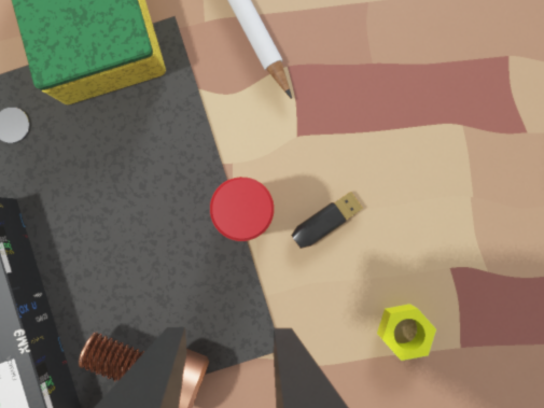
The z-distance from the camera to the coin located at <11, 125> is 0.262 metres.
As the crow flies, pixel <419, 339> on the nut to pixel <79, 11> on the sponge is 0.258 metres.
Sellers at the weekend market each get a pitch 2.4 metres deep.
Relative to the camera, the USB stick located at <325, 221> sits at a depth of 0.257 metres.
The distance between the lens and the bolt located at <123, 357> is 0.236 metres.
